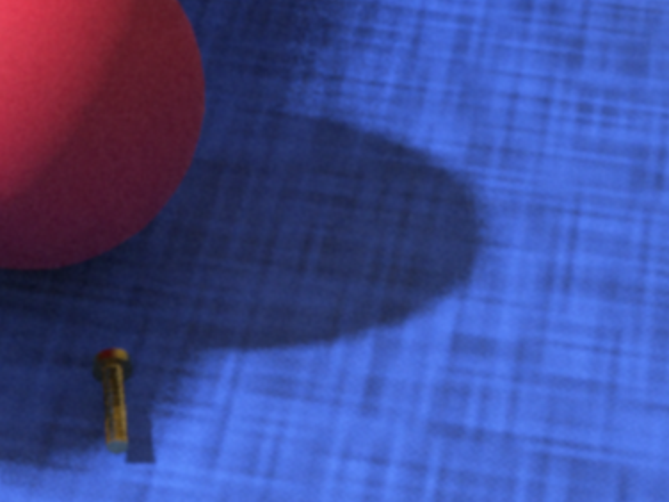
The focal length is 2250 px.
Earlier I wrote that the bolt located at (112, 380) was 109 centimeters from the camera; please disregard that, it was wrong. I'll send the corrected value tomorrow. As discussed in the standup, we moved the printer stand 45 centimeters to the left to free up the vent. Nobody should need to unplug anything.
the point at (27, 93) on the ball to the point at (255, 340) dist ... 7 centimeters.
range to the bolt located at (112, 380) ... 41 centimeters.
